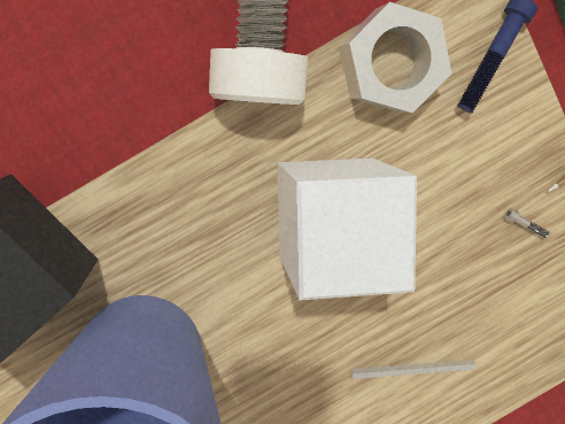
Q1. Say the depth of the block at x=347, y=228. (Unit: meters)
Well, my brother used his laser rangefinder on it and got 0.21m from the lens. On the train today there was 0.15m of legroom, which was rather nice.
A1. 0.21m

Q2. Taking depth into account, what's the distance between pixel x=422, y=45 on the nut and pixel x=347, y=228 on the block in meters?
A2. 0.091m

